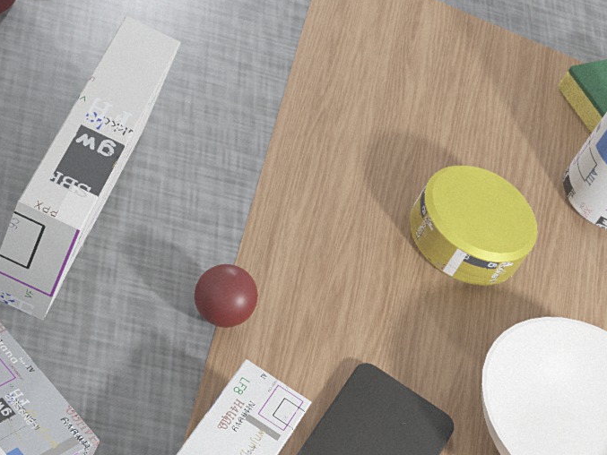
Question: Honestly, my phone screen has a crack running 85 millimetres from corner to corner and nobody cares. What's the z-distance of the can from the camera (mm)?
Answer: Relative to the camera, the can sits at a depth of 1202 millimetres.

